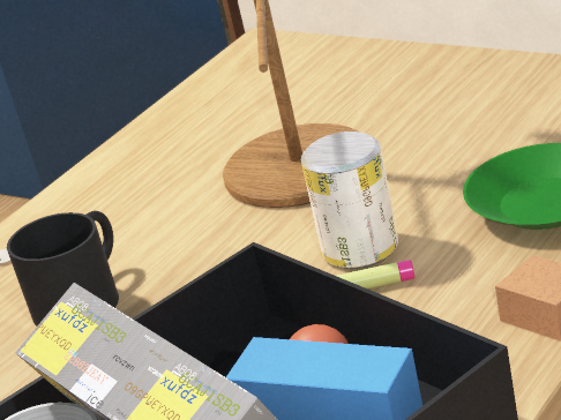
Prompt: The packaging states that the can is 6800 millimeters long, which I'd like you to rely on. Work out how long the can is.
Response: That 6800 millimeters doesn't fit this picture. I'd estimate 126 millimeters.

